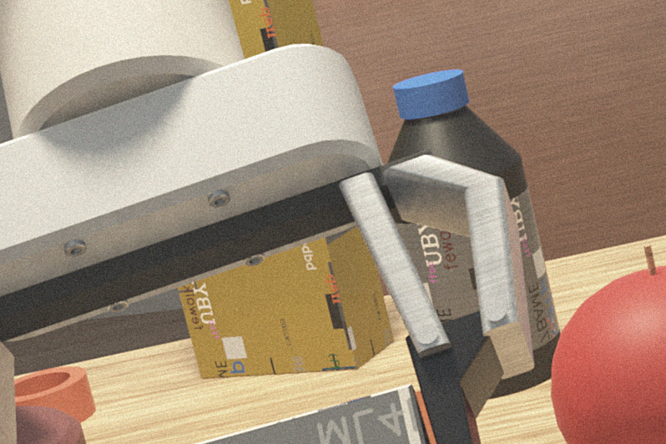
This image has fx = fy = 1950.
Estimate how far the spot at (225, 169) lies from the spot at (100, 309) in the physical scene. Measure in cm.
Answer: 5.5 centimetres
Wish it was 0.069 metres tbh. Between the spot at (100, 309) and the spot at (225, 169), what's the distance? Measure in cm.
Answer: 5.5 centimetres
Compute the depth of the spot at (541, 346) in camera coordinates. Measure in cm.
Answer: 81.2 centimetres
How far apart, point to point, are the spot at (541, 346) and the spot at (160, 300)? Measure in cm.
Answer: 371.5 centimetres
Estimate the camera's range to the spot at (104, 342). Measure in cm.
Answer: 434 centimetres
